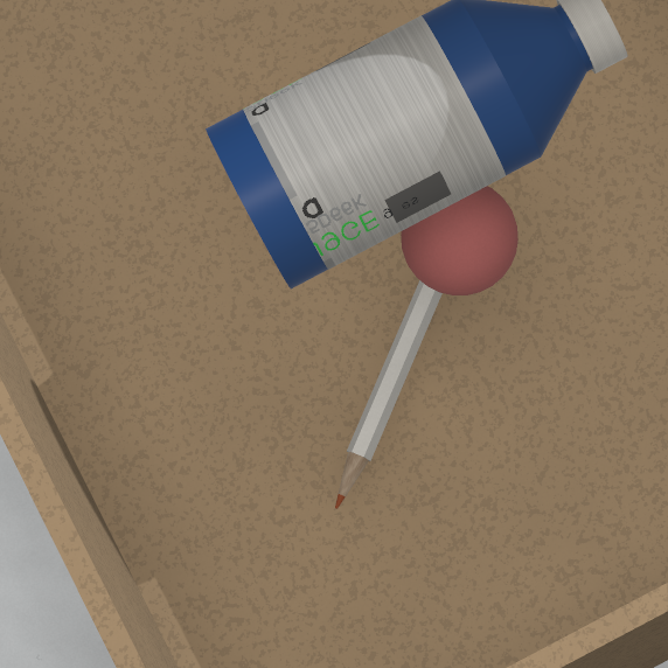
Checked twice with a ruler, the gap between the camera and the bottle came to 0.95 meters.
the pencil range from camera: 1 meter
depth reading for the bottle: 0.95 meters
